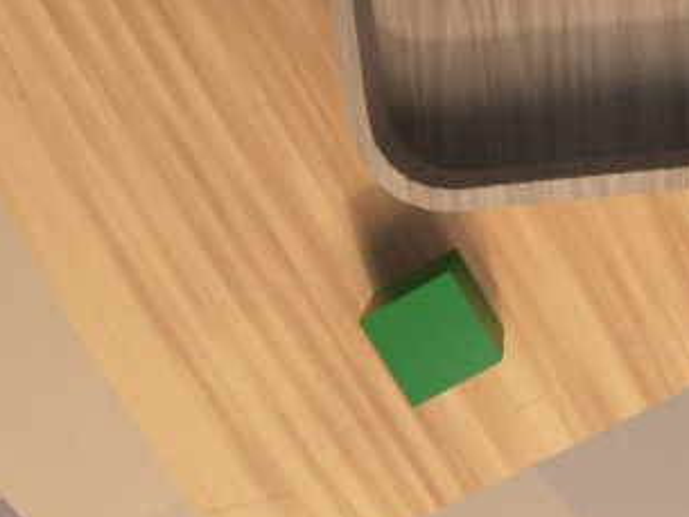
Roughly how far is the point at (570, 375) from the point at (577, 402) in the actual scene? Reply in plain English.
0.7 centimetres or so.

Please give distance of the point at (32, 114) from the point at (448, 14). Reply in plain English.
About 9.9 centimetres.

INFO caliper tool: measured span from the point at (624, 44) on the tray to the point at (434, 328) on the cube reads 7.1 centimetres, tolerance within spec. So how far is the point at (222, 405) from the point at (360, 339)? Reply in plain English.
I get 3.8 centimetres.

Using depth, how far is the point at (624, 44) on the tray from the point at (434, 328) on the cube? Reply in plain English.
Using the given value, 7.1 centimetres.

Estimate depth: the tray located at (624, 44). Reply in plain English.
The camera is 19.8 centimetres from the tray located at (624, 44).

